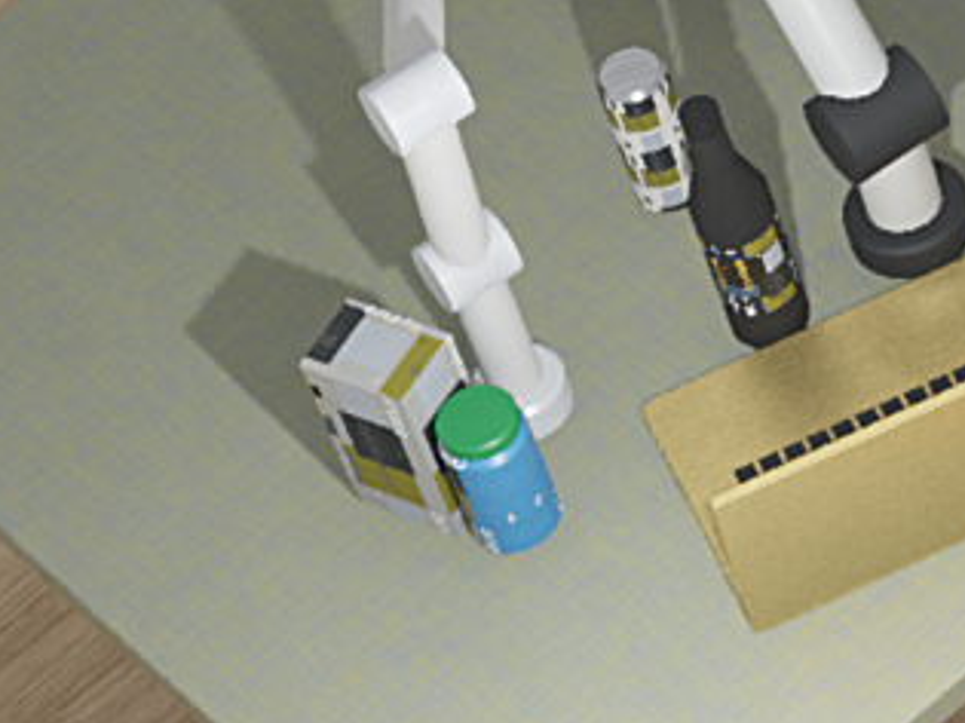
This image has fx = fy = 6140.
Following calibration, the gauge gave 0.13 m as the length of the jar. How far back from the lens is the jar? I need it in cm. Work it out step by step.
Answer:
Real span = 13.0 cm, as given
Endpoints: (463, 389), (531, 547)
Span in the image = sqrt((531 - 463)^2 + (547 - 389)^2) = 172 px
Distance from the camera = focal length * real span / span in the image = 6140 * 13.0 / 172 = 464.1 cm
